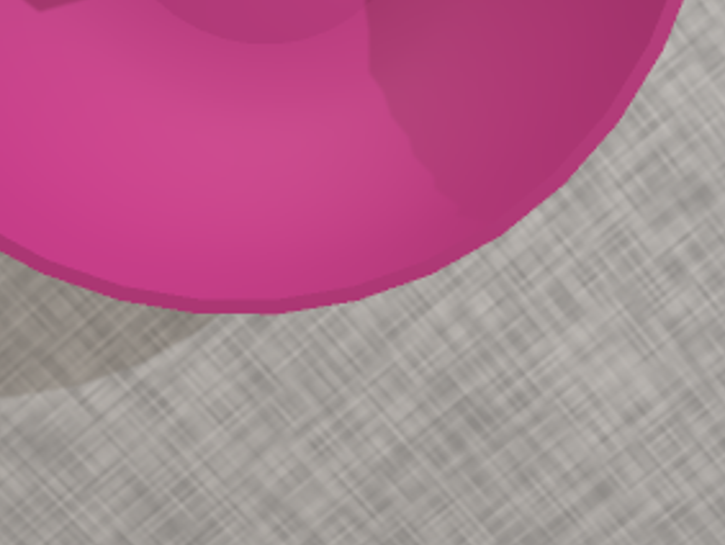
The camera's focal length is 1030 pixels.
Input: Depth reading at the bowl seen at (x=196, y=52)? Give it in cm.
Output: 24.5
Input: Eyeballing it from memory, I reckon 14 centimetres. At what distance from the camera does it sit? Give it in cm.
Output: 24.5
